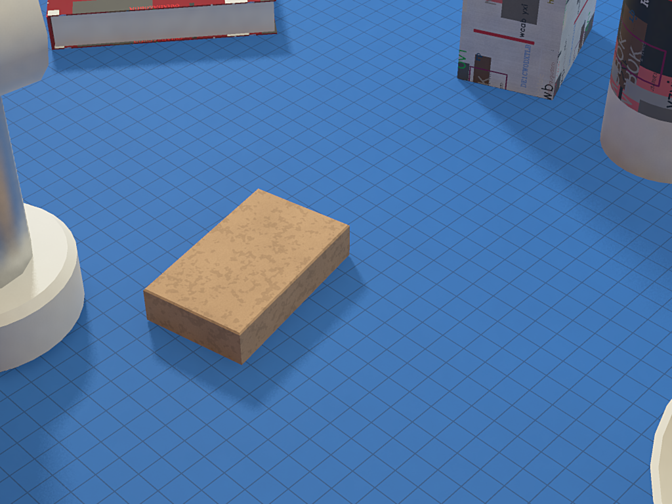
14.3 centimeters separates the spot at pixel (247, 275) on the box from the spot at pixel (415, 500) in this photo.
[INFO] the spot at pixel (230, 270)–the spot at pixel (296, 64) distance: 22.4 centimeters
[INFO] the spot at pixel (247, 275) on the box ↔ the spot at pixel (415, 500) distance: 14.3 centimeters
